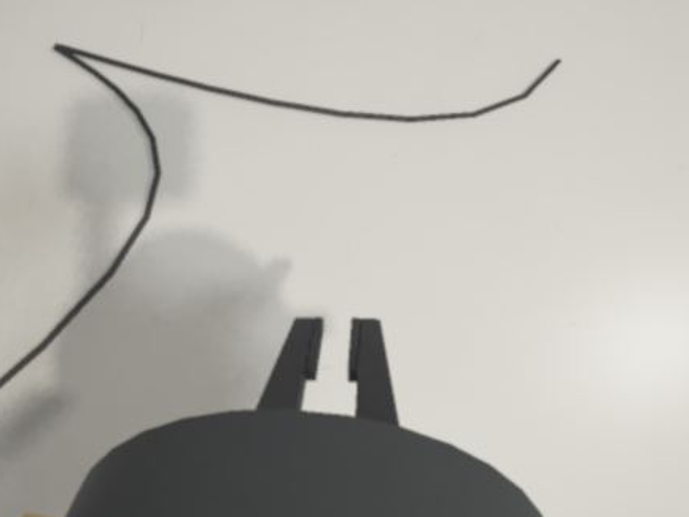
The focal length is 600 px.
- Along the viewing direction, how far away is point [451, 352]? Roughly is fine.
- roughly 27 centimetres
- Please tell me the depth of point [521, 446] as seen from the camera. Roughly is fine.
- roughly 26 centimetres
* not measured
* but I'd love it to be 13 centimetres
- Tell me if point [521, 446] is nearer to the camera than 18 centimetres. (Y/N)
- N
